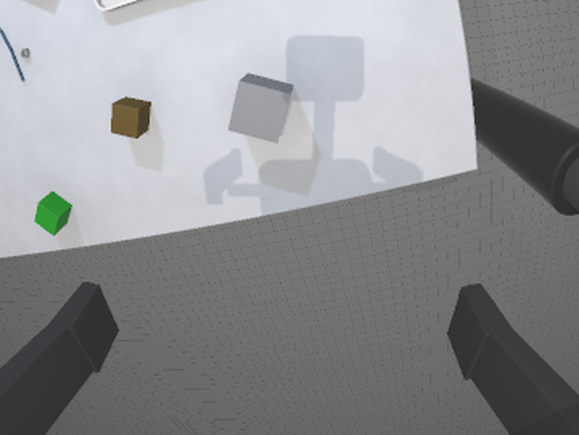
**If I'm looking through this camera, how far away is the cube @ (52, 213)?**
33.2 centimetres

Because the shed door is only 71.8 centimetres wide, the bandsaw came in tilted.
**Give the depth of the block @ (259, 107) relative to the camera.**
25.5 centimetres

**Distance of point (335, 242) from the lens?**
140.5 centimetres

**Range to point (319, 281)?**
150.9 centimetres

